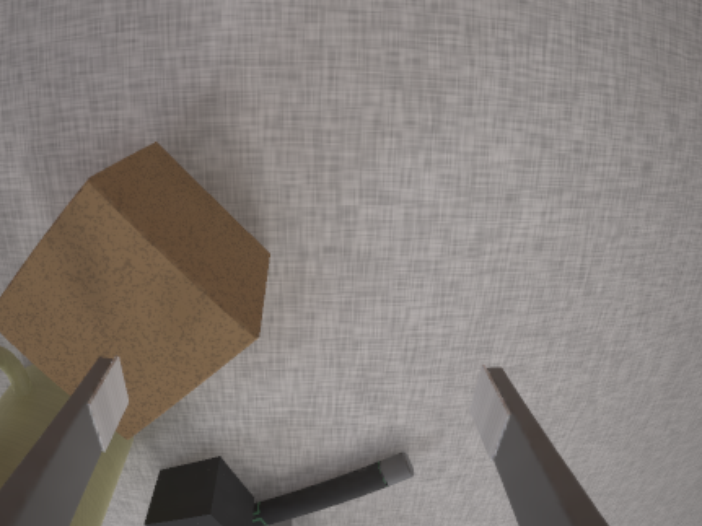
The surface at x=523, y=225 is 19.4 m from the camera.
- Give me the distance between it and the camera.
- 19.4 m can't be right. It looks like about 19.4 cm.
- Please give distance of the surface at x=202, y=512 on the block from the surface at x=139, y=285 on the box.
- 14 cm
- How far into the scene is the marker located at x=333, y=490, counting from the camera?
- 23.1 cm
